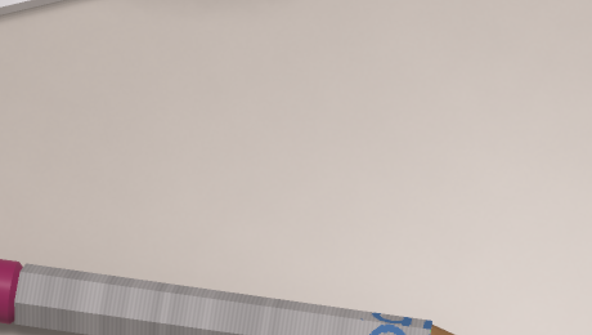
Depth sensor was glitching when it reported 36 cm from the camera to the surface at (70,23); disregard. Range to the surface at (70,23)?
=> Approx. 51.1 cm.
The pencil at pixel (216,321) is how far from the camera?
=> Approx. 48.6 cm.
